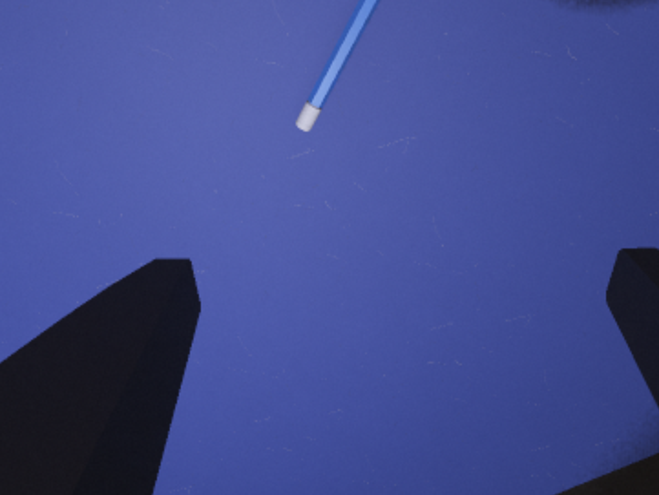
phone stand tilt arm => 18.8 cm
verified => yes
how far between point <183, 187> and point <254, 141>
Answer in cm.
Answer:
5.1
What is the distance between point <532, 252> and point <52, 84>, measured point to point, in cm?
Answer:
28.8
